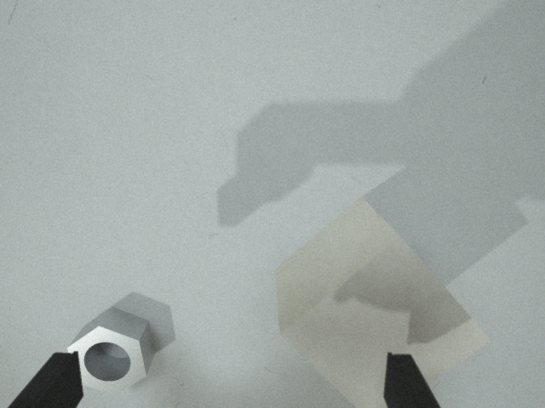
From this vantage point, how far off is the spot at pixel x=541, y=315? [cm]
It's roughly 20.2 centimetres from the lens.

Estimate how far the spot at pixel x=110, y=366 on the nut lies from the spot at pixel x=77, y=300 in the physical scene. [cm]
~3.6 centimetres

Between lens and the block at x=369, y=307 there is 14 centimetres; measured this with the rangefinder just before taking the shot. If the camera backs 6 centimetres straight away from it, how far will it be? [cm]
It works out to 20 centimetres.

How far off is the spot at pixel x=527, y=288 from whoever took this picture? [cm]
The camera is 20.1 centimetres from the spot at pixel x=527, y=288.

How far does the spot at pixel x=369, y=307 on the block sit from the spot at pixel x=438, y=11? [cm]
It comes to 12.3 centimetres.

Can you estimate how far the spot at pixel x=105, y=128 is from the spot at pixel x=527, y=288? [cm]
I get 21.4 centimetres.

